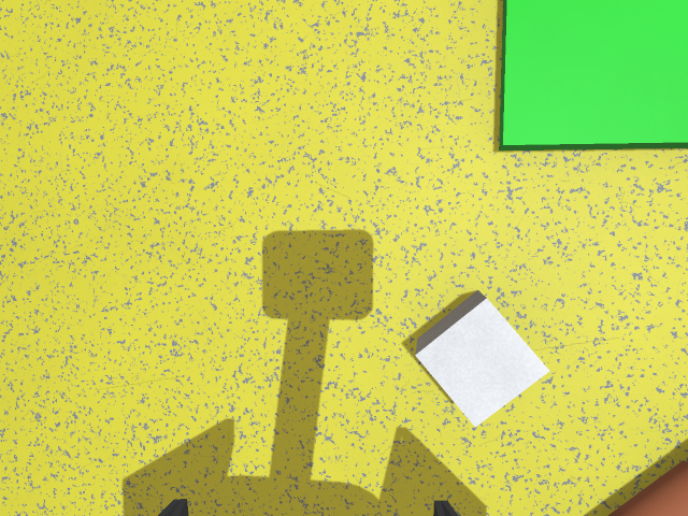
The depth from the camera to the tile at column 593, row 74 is 15.2 cm.
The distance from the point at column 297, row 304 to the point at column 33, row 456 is 13 cm.
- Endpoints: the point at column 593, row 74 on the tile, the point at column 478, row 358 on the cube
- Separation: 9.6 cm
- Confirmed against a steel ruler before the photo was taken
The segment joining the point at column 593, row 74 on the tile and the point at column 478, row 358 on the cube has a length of 9.6 cm.
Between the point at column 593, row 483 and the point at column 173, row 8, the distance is 23 cm.
